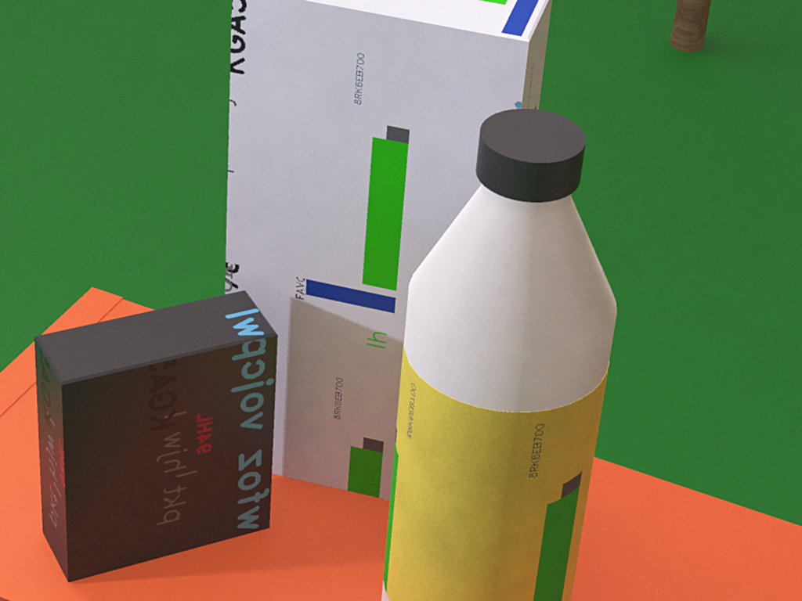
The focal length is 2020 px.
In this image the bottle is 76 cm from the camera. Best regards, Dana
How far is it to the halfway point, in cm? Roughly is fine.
38 cm
